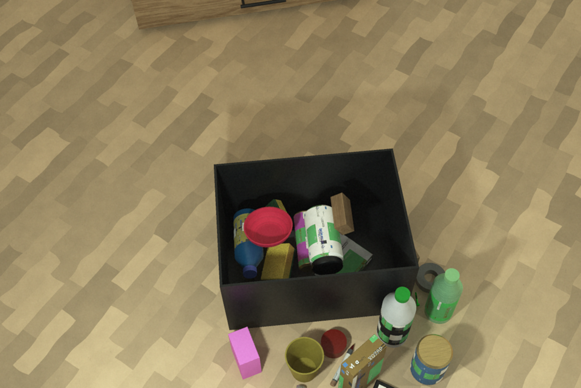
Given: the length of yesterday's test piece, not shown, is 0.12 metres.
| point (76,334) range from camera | 1.6 metres. |
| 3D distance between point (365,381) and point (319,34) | 1.1 metres. |
